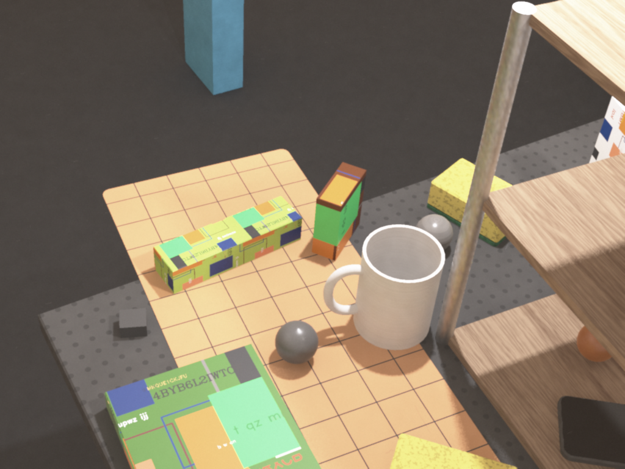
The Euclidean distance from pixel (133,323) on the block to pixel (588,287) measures 44 cm.
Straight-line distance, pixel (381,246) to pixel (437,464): 23 cm.
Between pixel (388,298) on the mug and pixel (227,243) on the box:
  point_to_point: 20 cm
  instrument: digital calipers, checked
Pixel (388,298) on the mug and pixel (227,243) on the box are 20 cm apart.
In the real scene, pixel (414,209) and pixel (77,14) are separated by 187 cm, point to point.
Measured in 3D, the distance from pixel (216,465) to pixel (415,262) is 30 cm.
